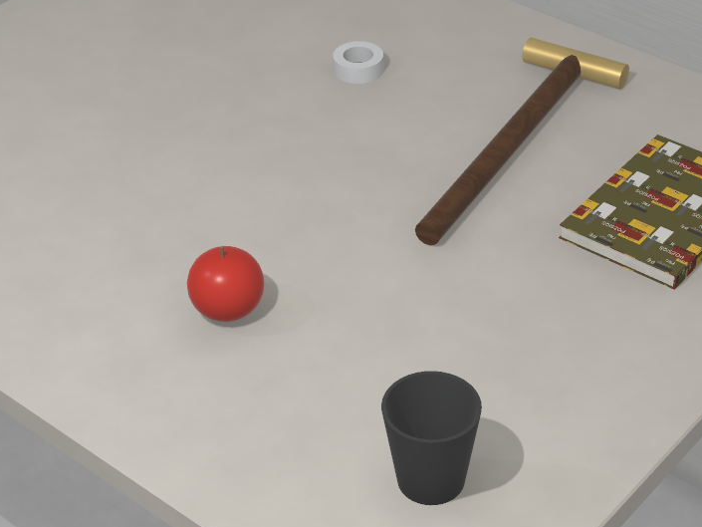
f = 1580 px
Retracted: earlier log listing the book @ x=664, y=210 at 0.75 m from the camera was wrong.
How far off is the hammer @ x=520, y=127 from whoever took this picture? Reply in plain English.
1.54 m, roughly.
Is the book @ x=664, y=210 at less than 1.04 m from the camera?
no
